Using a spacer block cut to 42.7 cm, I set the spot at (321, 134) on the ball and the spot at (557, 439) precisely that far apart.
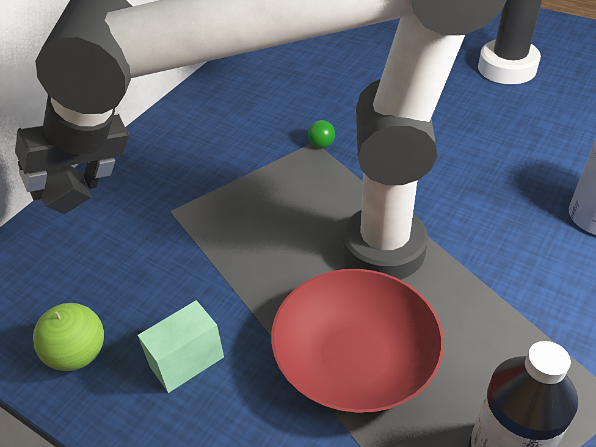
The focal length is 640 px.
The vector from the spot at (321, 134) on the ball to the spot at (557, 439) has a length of 42.7 cm.
